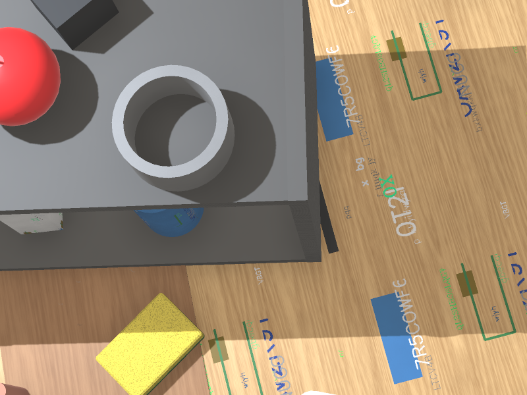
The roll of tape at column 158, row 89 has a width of 9.3 cm.
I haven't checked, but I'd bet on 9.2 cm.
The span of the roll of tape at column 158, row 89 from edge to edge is 9.3 cm.
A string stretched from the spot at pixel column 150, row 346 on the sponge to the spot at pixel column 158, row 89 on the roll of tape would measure 35.8 cm.
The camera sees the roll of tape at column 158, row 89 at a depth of 97.1 cm.
